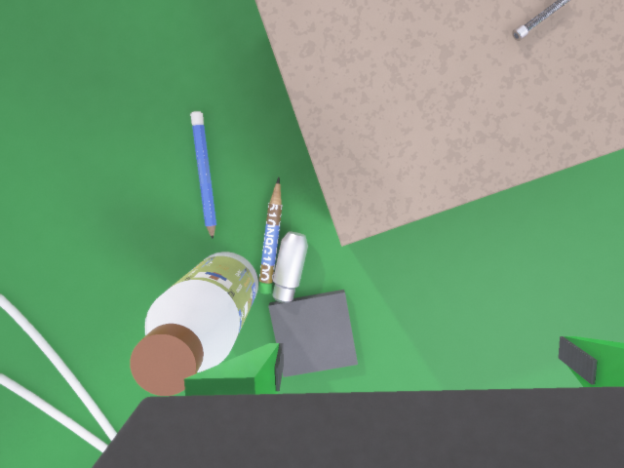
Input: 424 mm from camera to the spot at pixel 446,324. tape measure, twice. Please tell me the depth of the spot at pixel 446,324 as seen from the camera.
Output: 424 mm
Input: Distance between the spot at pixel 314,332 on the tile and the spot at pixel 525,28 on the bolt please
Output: 307 mm
